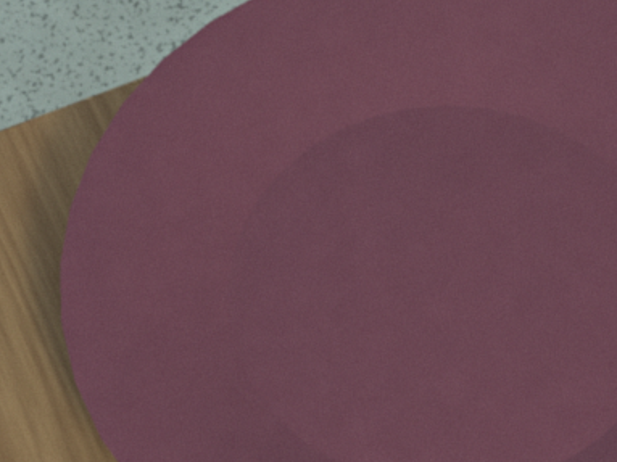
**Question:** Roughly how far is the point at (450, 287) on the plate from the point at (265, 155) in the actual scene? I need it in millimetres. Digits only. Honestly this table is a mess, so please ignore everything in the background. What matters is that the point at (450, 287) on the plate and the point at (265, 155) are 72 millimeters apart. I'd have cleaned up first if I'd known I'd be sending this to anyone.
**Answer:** 72

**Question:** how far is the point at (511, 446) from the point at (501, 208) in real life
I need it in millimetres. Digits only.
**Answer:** 80

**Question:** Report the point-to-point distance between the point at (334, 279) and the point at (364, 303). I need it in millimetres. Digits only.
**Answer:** 12

